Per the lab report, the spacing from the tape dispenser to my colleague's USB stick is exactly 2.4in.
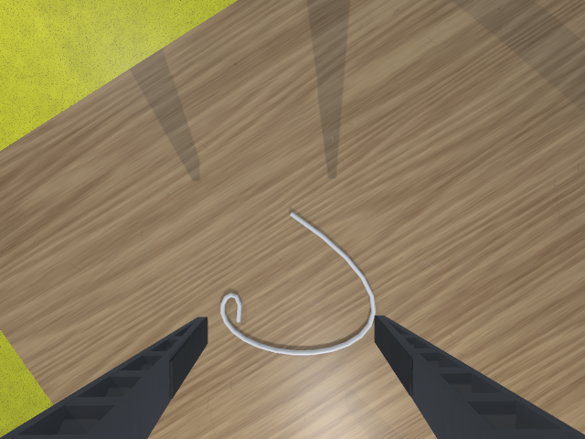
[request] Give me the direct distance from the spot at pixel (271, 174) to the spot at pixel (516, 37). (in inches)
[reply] Just about 10.4in.
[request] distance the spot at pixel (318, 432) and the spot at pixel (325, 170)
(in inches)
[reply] About 10in.
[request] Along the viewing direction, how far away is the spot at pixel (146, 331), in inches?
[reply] The spot at pixel (146, 331) sits about 8.3in away.
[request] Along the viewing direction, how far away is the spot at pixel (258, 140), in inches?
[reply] The camera is 8.1in from the spot at pixel (258, 140).
